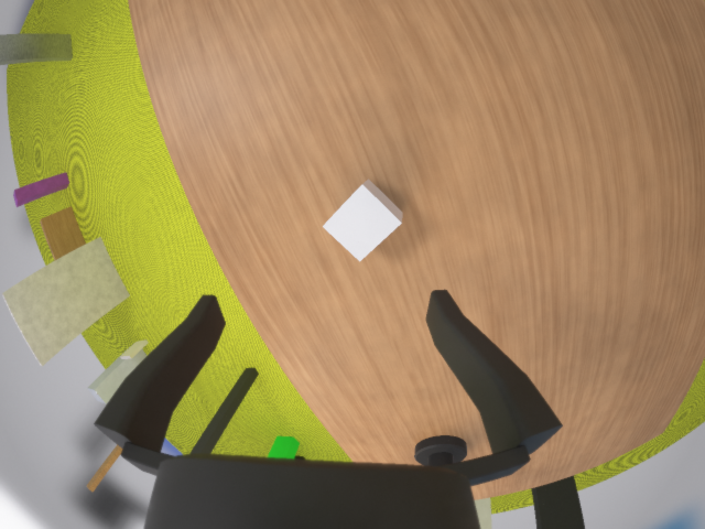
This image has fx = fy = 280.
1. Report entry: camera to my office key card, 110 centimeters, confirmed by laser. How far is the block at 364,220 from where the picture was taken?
22.4 centimeters
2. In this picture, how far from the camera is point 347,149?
23.5 centimeters
